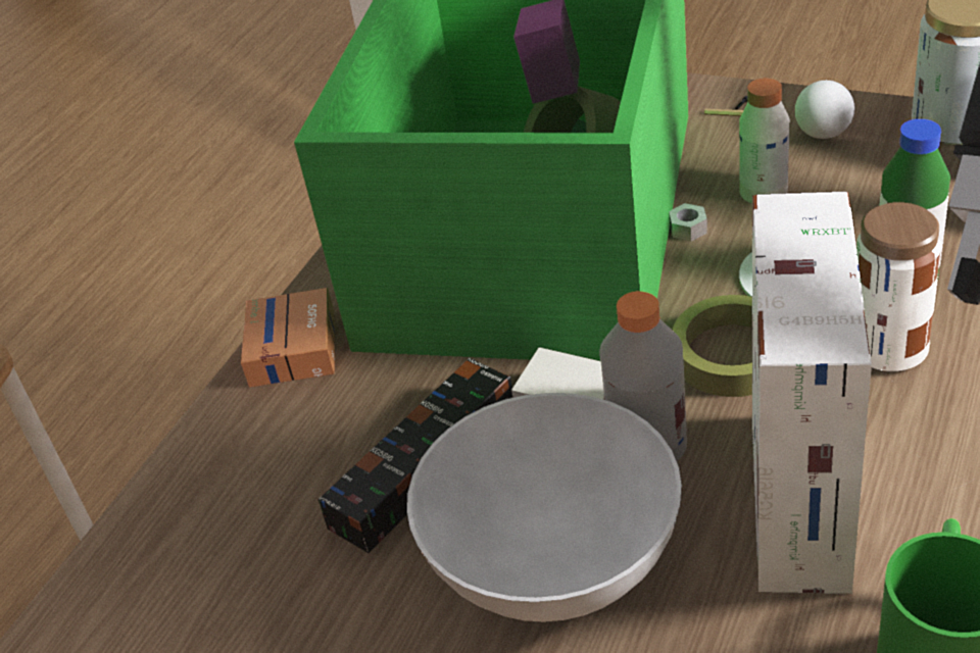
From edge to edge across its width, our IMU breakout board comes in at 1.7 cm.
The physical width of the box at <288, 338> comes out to 7.9 cm.
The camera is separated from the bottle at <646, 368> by 92.9 cm.
